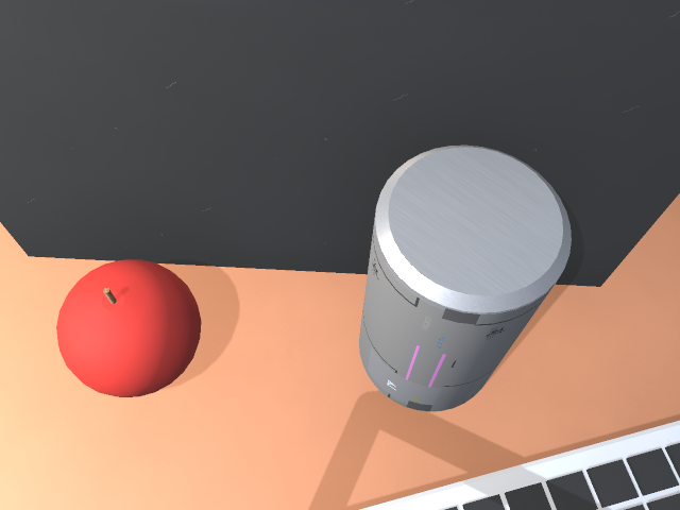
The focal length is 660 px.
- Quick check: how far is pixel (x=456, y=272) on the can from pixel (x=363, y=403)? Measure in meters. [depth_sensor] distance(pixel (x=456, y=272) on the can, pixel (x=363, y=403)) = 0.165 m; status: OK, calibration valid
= 0.165
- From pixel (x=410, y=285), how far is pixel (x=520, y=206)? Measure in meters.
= 0.063
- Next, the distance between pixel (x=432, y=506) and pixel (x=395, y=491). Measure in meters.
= 0.028
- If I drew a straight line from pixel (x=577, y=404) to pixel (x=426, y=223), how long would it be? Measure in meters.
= 0.202
